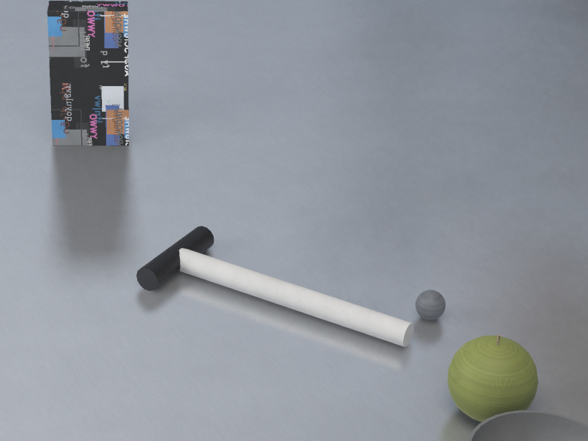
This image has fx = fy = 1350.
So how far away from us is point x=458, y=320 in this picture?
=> Somewhere near 1.39 m.
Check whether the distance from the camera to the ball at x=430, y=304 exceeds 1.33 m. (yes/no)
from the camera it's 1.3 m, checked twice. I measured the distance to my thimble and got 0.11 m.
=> no
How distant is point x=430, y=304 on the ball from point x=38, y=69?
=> I get 0.77 m.
